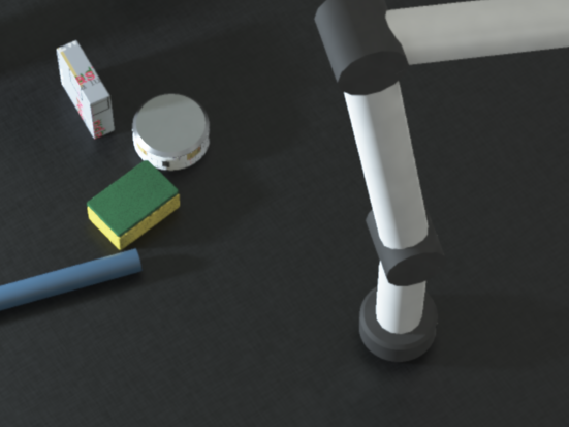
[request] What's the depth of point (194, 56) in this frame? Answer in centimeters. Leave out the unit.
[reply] 253
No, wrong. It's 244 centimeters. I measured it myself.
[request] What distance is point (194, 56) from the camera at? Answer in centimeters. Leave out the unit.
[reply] 244
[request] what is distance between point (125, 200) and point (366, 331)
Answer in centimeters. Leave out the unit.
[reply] 29
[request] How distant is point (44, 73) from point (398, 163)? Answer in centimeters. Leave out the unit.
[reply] 62
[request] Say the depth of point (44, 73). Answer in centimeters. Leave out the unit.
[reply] 243
